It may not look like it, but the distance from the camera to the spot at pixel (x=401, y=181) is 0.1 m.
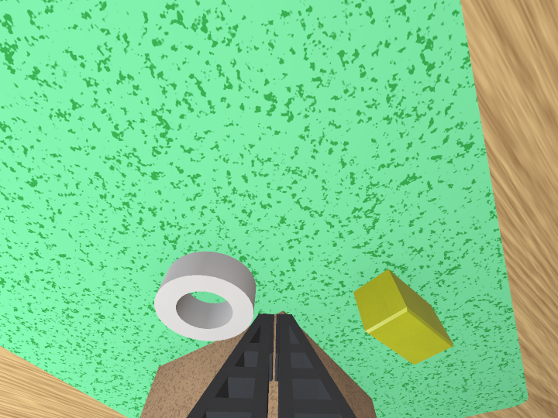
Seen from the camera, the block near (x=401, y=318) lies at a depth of 0.105 m.
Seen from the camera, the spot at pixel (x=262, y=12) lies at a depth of 0.074 m.
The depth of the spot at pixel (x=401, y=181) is 0.1 m.
